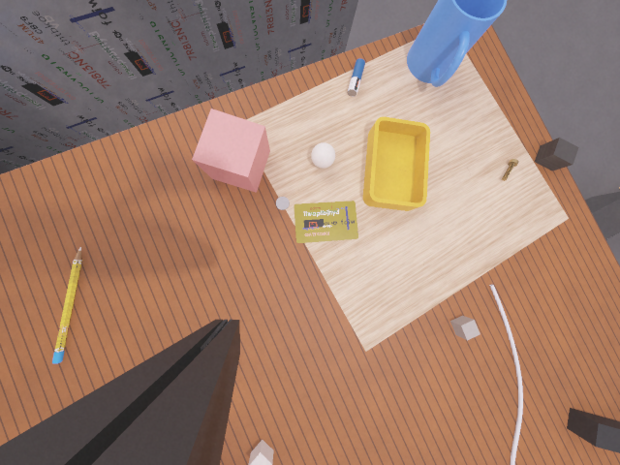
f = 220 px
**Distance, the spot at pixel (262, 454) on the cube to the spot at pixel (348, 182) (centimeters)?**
34.9 cm

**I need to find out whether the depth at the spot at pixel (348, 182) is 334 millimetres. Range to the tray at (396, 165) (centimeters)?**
32.1 cm

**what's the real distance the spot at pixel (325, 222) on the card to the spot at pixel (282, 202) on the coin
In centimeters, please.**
6.5 cm

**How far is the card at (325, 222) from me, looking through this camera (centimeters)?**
30.7 cm

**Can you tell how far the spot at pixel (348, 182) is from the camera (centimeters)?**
31.6 cm

